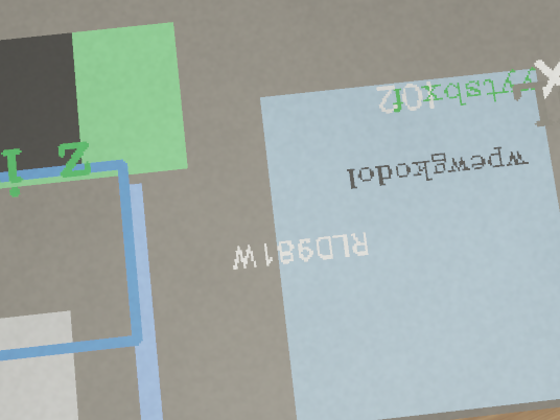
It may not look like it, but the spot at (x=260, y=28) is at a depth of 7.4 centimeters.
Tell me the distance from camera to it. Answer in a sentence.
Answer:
The distance between the lens and the spot at (x=260, y=28) is 7.4 centimeters.
